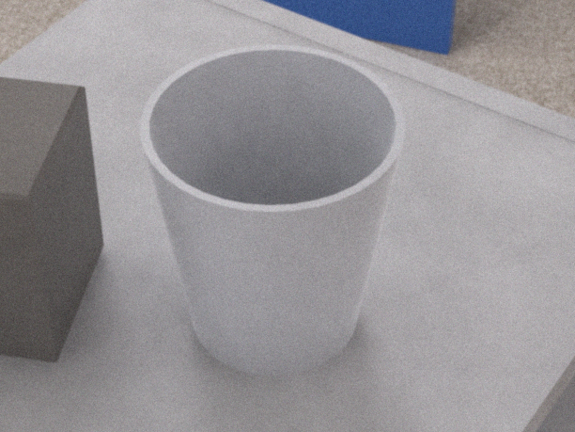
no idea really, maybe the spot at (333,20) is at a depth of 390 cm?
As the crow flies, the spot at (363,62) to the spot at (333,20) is 220.1 cm.
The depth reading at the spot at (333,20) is 281.5 cm.
